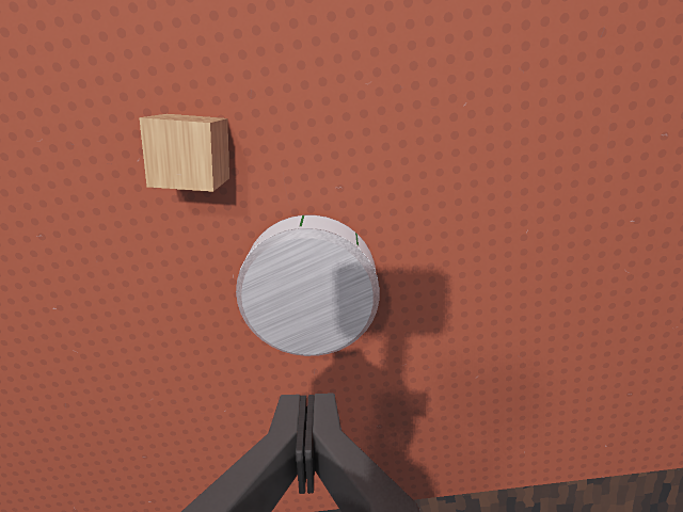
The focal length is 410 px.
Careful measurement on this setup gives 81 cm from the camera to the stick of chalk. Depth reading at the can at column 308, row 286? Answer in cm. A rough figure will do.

23 cm

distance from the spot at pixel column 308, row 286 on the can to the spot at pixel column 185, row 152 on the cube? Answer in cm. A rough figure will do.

10 cm

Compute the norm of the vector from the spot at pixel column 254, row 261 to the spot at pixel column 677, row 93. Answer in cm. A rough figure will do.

26 cm

